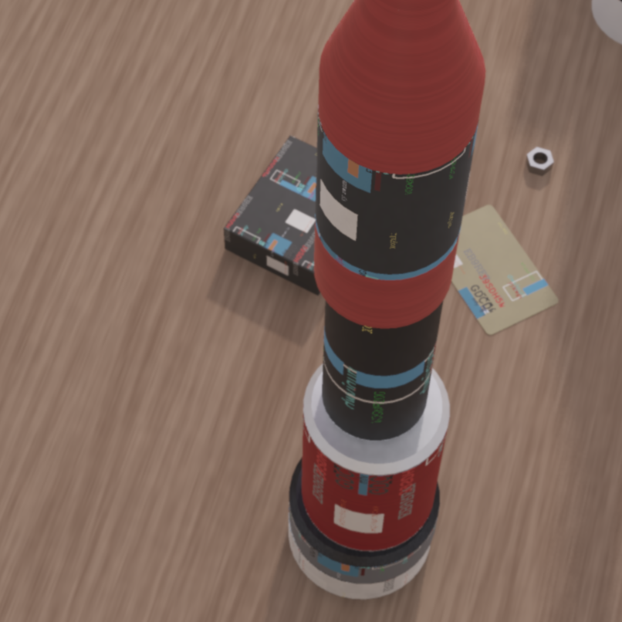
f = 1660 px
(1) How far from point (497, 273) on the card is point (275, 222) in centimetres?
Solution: 14.9 centimeters
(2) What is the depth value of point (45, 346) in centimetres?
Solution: 105.4 centimeters
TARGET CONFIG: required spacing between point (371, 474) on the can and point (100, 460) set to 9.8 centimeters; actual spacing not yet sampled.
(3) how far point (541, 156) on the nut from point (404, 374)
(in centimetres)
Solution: 40.4 centimeters
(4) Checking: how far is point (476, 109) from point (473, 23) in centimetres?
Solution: 60.9 centimeters
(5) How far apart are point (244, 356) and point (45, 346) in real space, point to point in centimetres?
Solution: 12.7 centimeters
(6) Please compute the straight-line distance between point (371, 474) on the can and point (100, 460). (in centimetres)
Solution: 25.1 centimeters
